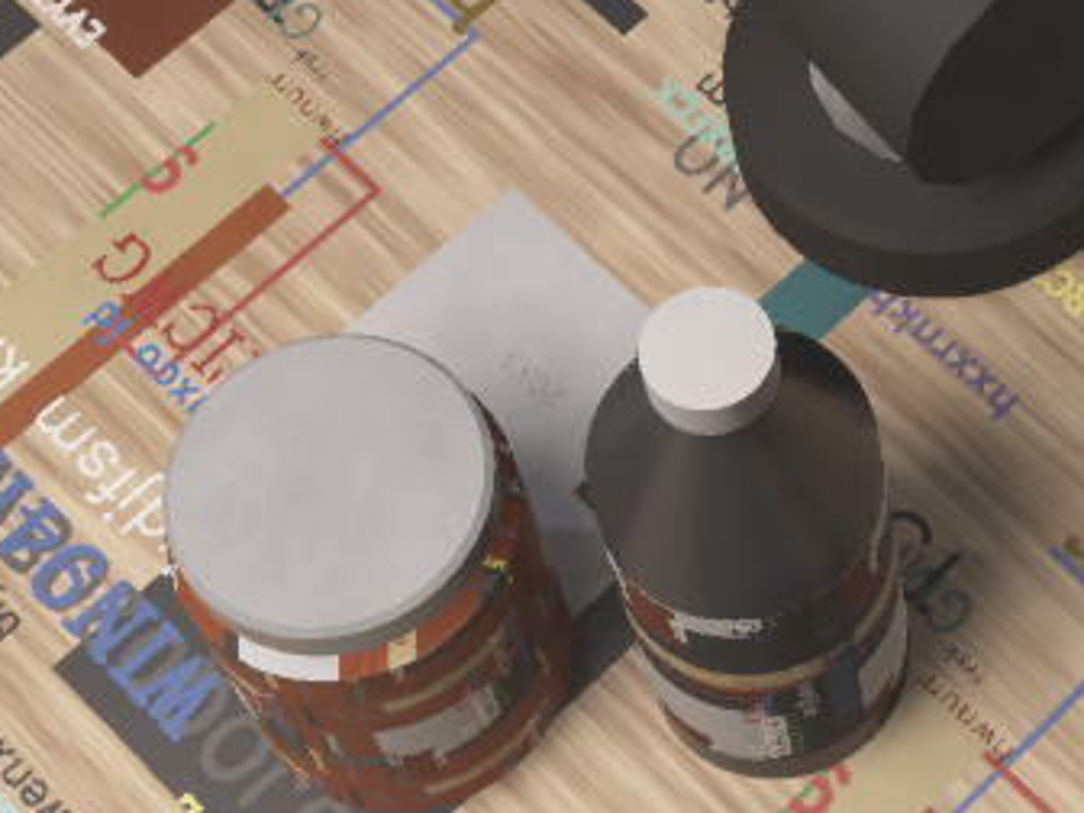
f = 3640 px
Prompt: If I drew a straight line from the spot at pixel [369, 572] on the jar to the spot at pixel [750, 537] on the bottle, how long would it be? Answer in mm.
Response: 92 millimeters

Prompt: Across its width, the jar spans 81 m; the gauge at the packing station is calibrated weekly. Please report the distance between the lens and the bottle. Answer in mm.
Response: 820 millimeters

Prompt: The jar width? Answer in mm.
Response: That 81 m doesn't fit this picture. I'd estimate 81 millimeters.

